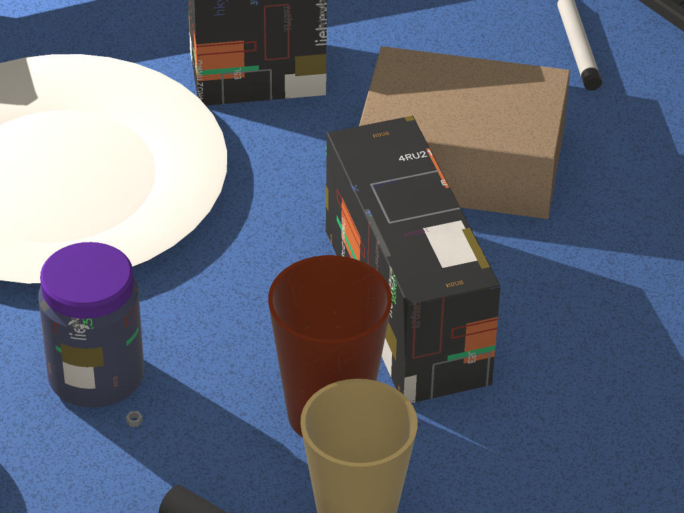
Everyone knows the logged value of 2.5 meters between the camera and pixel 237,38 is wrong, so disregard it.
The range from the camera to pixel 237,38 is 1.7 meters.
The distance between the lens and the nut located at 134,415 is 1.5 meters.
